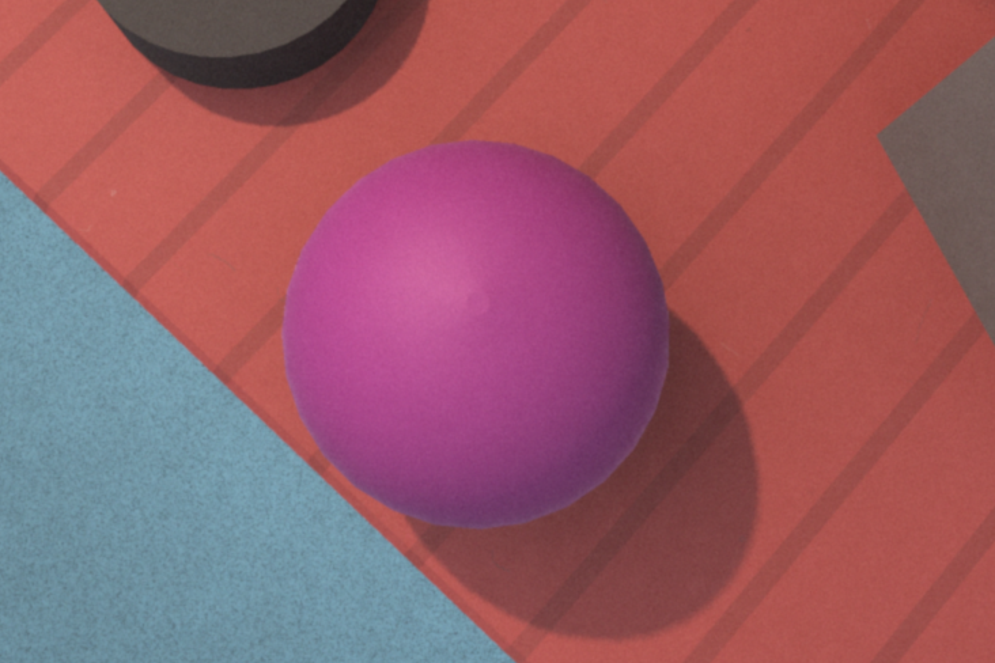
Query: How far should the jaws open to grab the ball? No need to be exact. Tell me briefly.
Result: About 6 cm.
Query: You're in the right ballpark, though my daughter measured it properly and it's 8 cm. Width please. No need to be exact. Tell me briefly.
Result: 8 cm wide.
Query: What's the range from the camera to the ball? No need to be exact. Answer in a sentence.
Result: The camera is 21 cm from the ball.
